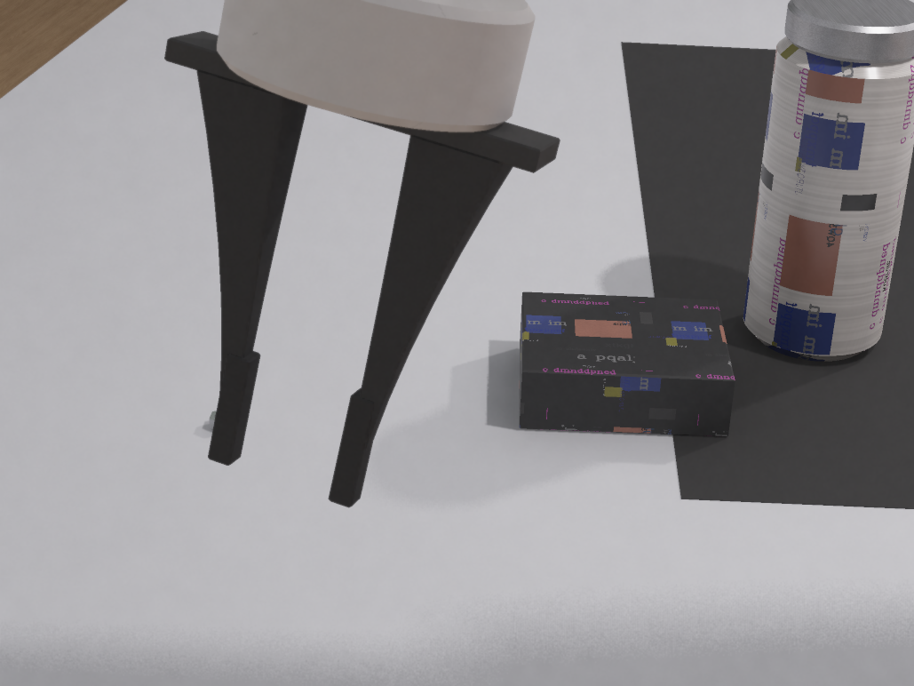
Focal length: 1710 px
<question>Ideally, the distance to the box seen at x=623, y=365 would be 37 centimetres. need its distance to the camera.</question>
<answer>68.9 centimetres.</answer>
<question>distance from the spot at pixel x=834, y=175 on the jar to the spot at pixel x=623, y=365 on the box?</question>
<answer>12 centimetres.</answer>
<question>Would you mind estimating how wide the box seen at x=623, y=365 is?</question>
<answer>8.6 centimetres.</answer>
